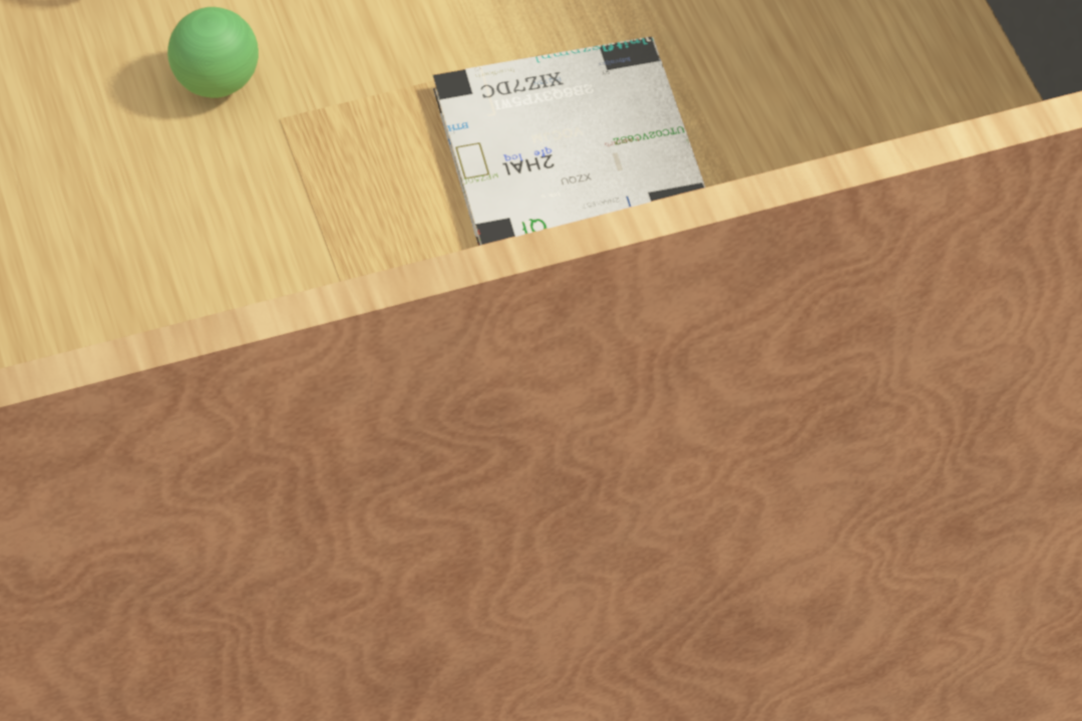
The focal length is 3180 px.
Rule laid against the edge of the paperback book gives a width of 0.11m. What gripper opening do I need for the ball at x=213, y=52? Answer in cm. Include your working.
Depth ≈ 217.8 cm
Edge pixels: (172, 72), (253, 32)
Size in the image = √((253 − 172)² + (72 − 32)²) = 90 px
Physical size = depth × size in the image / focal length = 217.8 × 90 / 3180 = 6.2 cm
